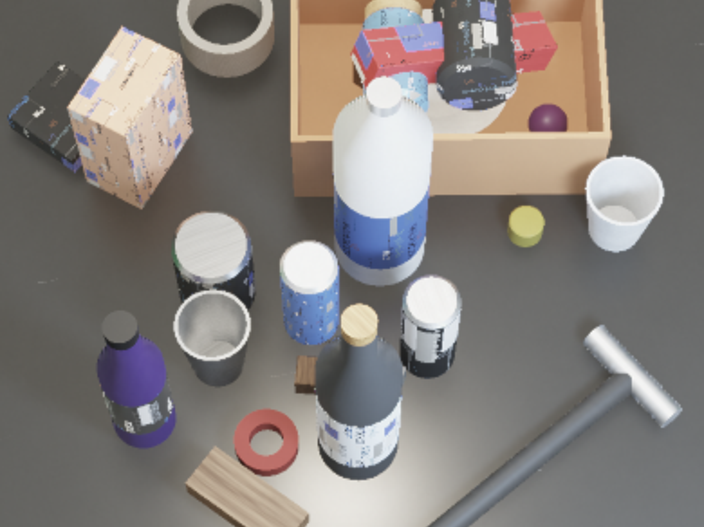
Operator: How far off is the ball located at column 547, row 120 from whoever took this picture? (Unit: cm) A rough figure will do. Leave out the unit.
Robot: 206
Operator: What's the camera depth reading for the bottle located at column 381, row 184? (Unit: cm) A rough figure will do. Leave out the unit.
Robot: 183
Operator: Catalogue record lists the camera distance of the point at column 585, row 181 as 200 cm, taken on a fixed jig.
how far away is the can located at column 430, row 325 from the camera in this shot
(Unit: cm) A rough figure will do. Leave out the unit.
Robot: 183
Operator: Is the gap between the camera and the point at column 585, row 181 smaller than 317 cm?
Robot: yes
